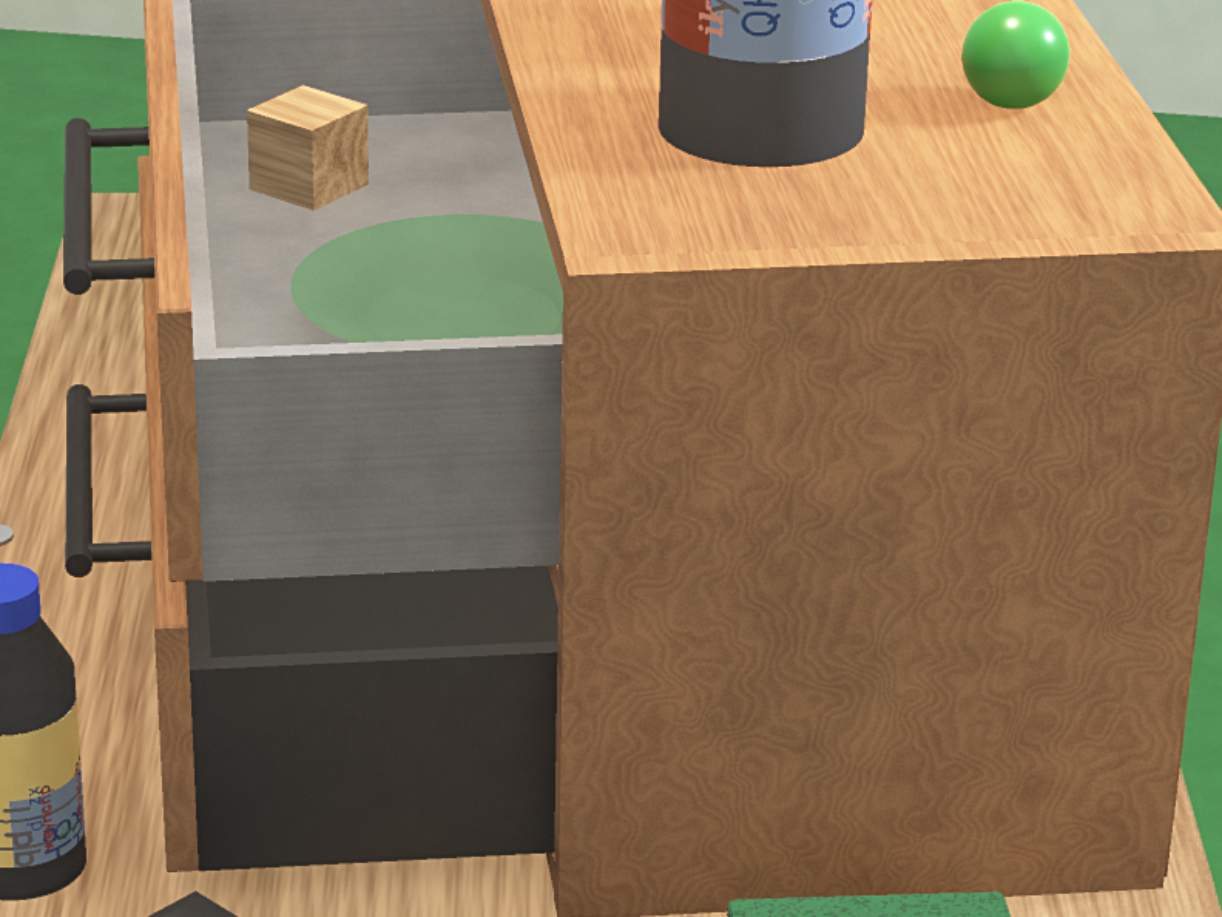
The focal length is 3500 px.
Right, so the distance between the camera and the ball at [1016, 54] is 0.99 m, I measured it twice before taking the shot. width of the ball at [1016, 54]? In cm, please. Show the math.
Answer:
Distance ≈ 99.0 cm (from the question)
Edges: (977, 93), (1054, 17)
Size in the image = √((1054 - 977)² + (93 - 17)²) = 108 px
True size = distance · size in the image / focal length = 99.0 · 108 / 3500 = 3.1 cm
